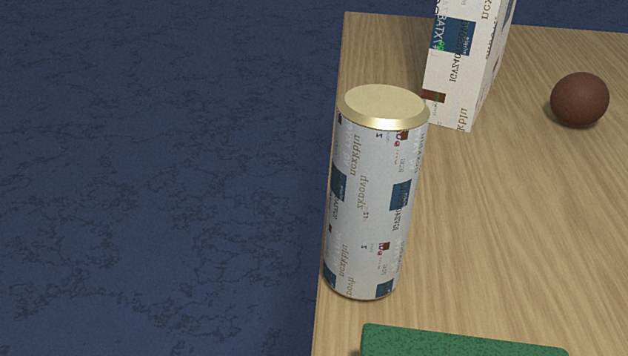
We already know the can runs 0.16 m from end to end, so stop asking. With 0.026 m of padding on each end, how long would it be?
0.212 m
